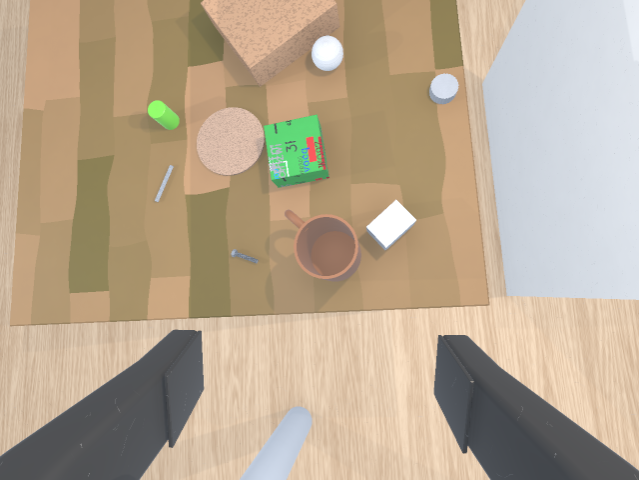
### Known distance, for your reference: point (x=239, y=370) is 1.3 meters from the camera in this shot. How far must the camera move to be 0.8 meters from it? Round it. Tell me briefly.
Going by the figure you gave, it's 0.5 meters.

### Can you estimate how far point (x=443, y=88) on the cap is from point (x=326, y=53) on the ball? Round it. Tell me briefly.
0.16 meters

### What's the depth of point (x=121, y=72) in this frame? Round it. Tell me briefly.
Depth: 0.57 meters.

